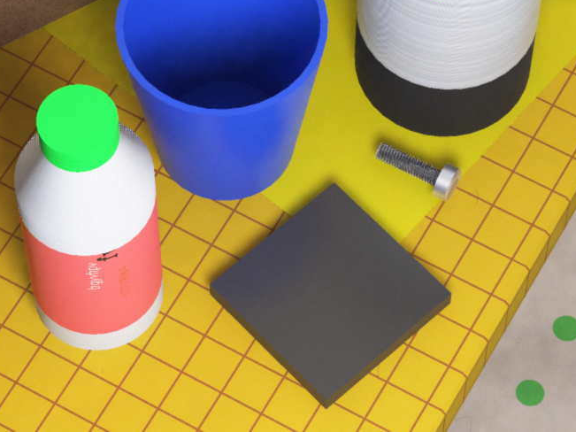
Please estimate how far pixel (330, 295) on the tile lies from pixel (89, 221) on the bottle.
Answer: 134 mm
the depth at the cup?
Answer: 1180 mm
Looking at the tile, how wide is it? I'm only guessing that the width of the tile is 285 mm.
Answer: 72 mm
